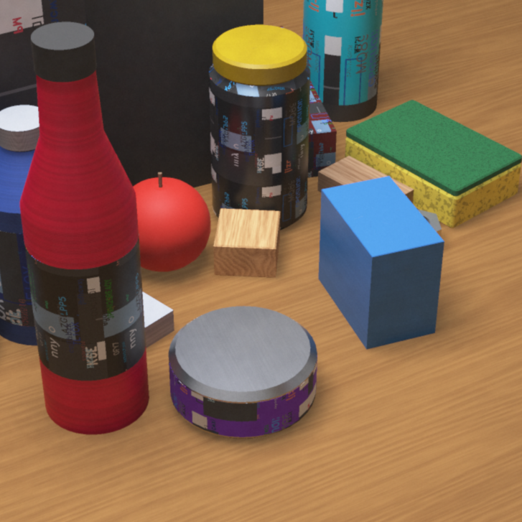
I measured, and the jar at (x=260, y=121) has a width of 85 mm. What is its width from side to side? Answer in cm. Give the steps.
Physical span ≈ 8.5 cm, as given
Answer: 8.5 cm
